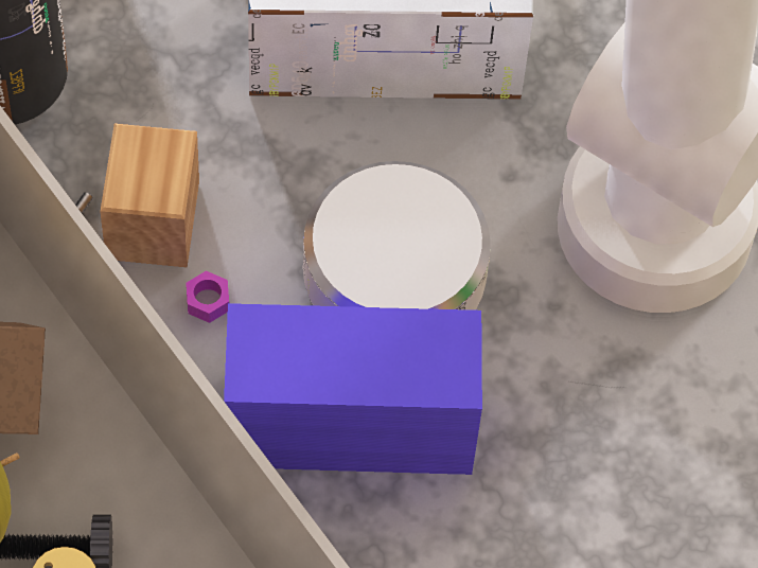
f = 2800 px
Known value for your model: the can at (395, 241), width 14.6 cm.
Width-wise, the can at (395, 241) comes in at 14.6 cm.
